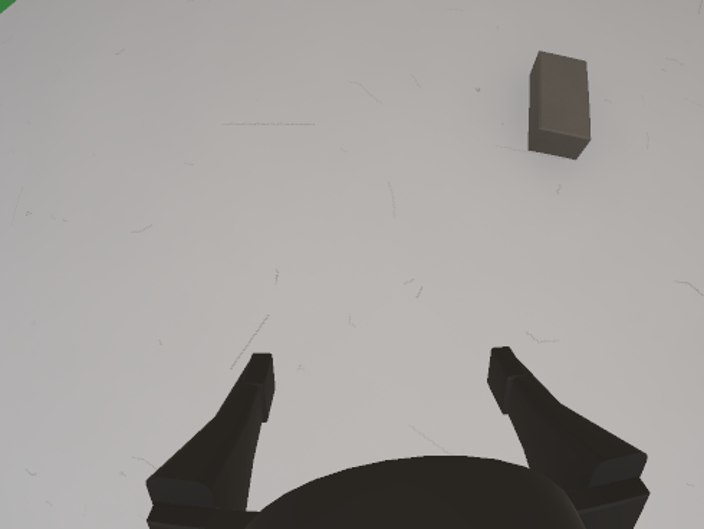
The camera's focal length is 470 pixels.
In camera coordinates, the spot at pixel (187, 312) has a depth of 7.8 inches.
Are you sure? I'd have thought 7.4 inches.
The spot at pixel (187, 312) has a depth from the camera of 7.8 inches.
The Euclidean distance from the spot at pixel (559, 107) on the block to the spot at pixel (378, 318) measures 4.7 inches.
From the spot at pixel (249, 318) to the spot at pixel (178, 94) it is 5 inches.
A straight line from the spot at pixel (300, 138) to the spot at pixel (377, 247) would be 2.5 inches long.
